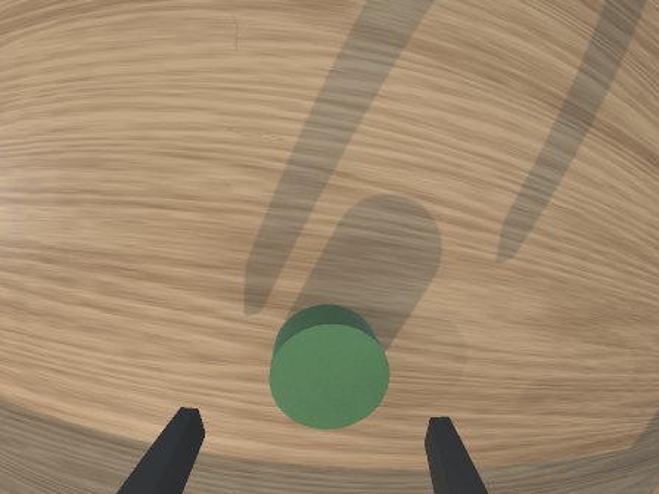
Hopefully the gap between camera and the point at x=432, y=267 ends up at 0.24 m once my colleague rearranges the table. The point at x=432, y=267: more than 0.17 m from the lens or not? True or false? False.
